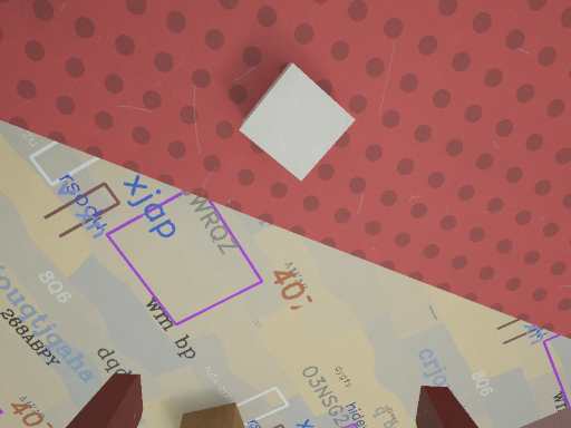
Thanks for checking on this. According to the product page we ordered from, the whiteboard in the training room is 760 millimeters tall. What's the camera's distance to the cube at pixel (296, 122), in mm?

approx. 183 millimeters

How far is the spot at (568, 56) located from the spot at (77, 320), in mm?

approx. 314 millimeters

